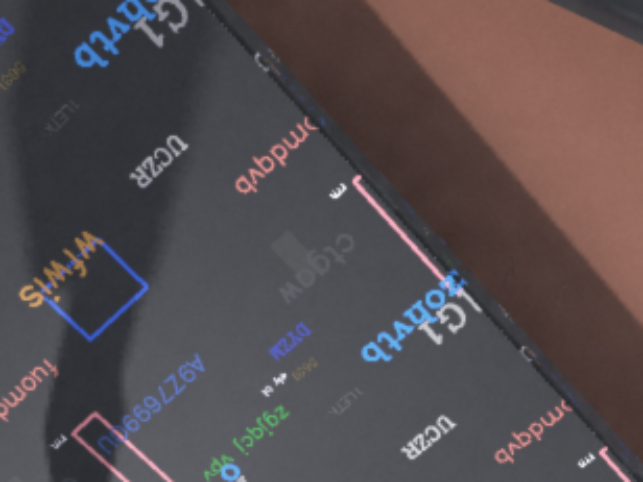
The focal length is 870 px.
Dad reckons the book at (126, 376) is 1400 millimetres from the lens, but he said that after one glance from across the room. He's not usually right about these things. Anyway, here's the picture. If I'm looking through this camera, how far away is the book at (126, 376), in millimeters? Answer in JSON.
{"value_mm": 145}
